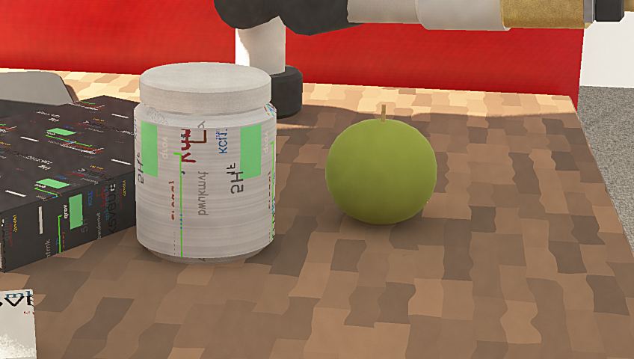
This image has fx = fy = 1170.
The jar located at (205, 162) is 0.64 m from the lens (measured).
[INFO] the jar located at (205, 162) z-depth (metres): 0.64
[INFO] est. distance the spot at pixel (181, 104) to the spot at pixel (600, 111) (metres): 4.362
